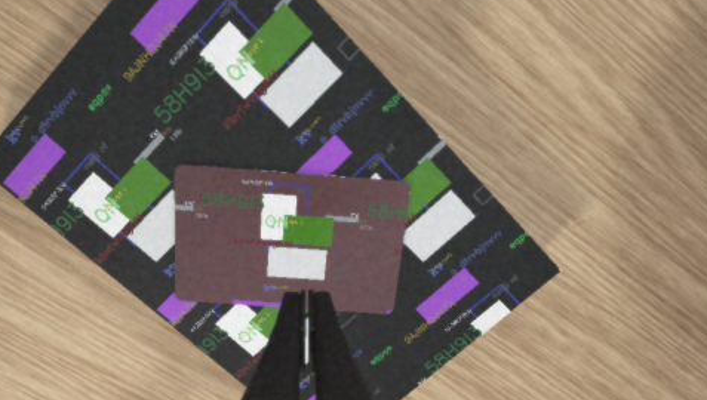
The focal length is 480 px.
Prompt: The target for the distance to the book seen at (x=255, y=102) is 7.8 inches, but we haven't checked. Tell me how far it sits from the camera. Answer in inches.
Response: around 6.5 inches

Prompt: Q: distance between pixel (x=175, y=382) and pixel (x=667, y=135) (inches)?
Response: around 9 inches

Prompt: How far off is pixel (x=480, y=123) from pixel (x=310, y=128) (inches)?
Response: around 2.6 inches

